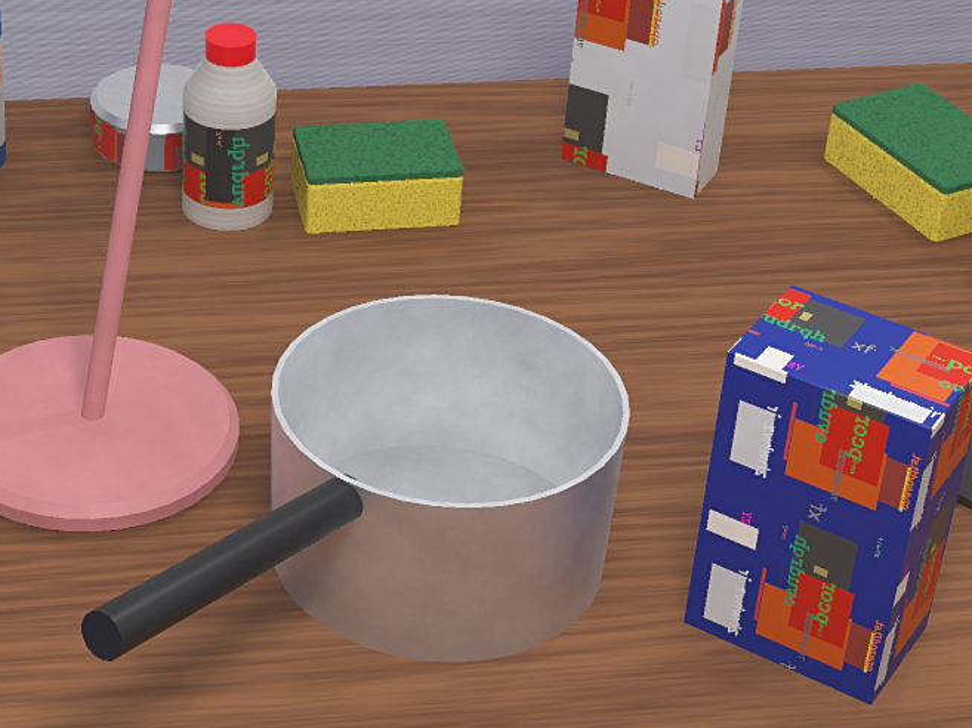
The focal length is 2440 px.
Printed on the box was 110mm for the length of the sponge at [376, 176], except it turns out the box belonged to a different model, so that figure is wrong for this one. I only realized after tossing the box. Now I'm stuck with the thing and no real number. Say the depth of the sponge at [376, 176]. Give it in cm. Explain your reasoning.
Real span: about 10.1 cm
Edge pixels: (291, 180), (461, 172)
Span in pixels = sqrt((461 - 291)^2 + (180 - 172)^2) = 170 px
Depth = focal length * real span / span in pixels = 2440 * 10.1 / 170 = 145.0 cm
